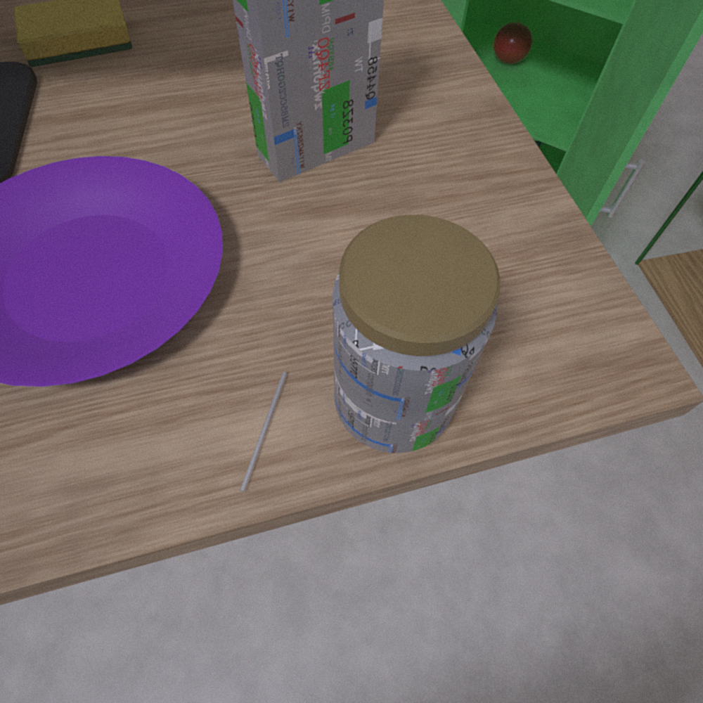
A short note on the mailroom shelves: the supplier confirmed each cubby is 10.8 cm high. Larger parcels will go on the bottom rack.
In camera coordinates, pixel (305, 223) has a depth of 42.6 cm.
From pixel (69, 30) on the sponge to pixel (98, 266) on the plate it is 27.5 cm.
